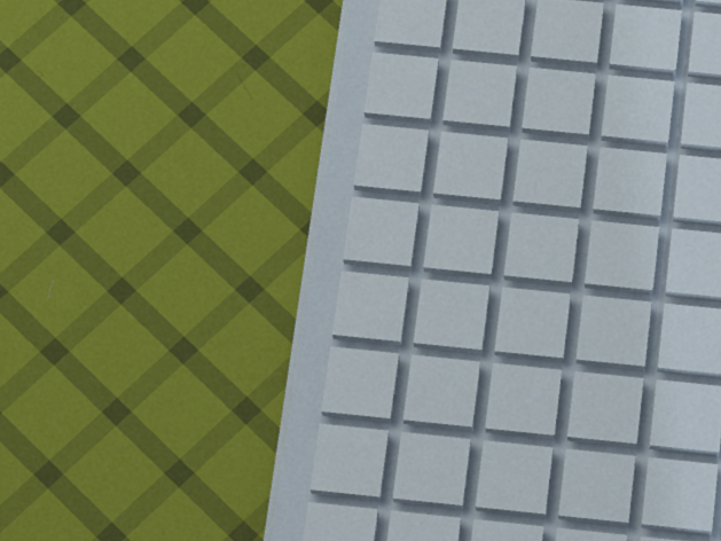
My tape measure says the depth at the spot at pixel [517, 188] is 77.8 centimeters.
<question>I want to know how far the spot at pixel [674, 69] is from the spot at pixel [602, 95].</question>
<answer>About 1.8 centimeters</answer>
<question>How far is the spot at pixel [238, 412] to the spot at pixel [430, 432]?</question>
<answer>About 5 centimeters</answer>
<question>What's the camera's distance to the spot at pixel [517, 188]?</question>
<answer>77.8 centimeters</answer>
